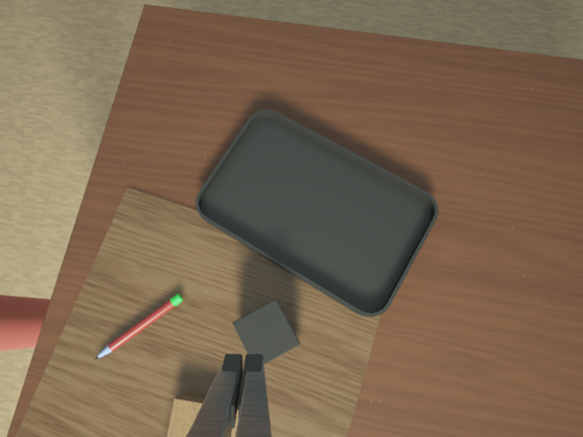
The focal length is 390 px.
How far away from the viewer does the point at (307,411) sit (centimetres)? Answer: 42.2 cm.
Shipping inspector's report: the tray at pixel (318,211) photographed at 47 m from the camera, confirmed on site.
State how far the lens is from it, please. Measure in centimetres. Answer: Roughly 47.3 cm. The 47 m figure must have the wrong number or unit.
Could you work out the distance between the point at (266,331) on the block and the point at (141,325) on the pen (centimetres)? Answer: 14.8 cm.
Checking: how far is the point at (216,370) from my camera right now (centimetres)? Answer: 43 cm.
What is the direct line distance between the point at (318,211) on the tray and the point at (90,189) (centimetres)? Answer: 28.6 cm.
